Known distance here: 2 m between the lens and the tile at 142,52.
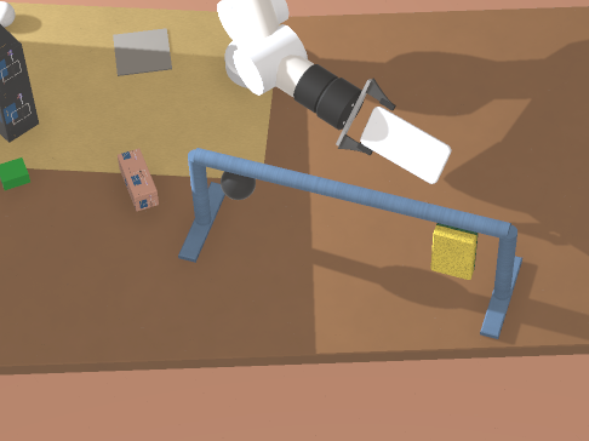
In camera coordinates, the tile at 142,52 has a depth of 2 m.
